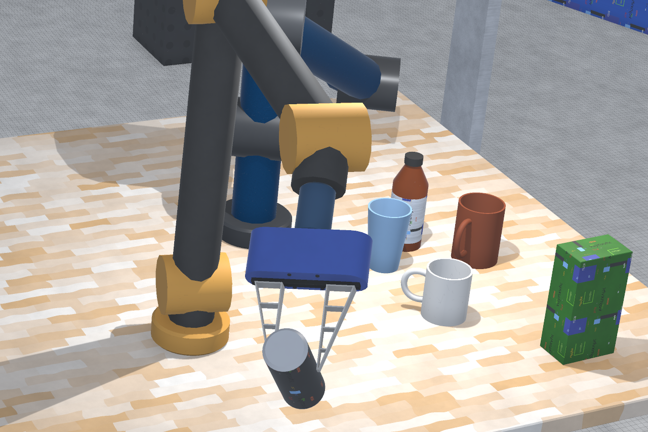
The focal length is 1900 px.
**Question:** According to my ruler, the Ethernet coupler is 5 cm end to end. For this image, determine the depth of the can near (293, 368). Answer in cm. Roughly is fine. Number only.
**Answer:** 215

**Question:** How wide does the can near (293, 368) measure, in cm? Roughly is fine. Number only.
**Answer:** 5

